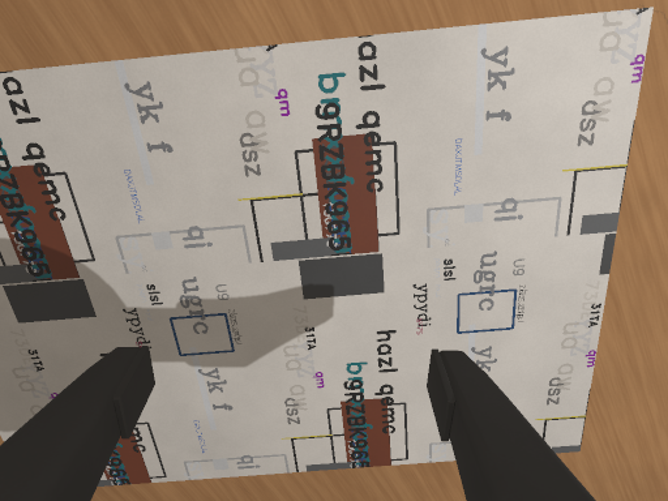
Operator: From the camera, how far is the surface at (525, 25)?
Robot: 16.9 cm
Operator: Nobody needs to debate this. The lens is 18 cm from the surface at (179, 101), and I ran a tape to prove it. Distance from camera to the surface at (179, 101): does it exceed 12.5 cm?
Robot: yes
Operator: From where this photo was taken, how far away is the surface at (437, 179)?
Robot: 19.3 cm
